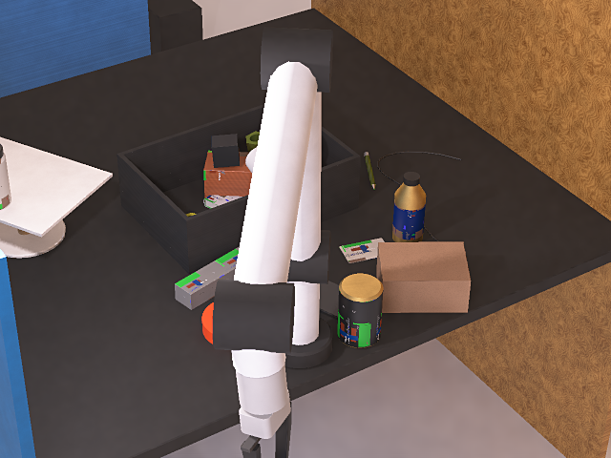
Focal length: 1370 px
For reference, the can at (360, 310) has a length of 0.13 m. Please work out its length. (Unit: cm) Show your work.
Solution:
Physical size ≈ 13.0 cm (as stated)
So the length is 13.0 cm.
